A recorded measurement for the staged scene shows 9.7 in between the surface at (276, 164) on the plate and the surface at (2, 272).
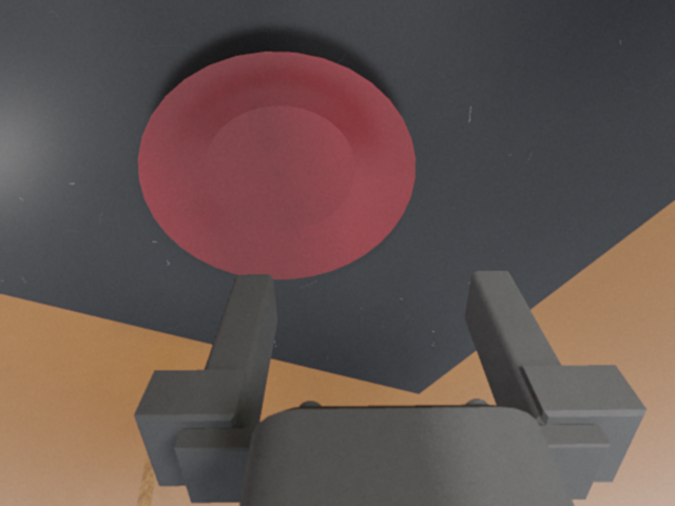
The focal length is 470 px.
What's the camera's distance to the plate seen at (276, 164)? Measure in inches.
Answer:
13.1 in
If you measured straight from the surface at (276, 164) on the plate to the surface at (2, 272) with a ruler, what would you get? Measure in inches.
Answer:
9.7 in
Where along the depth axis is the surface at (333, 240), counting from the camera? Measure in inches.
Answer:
15 in
